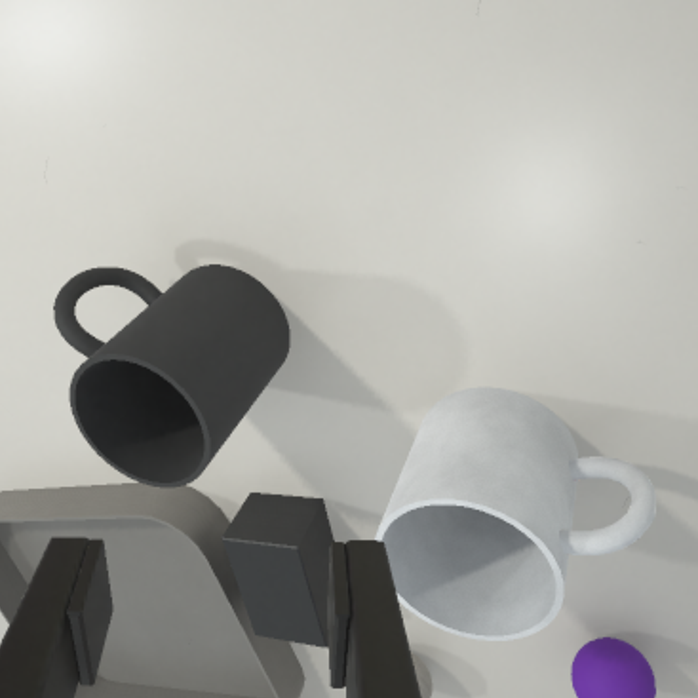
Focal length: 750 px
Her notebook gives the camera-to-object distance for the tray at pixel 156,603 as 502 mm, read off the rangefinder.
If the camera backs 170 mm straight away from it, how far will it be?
That would be 672 mm.
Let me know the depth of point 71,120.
It's 333 mm away.
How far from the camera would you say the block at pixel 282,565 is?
It's 384 mm away.
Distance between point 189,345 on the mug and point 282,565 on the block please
145 mm
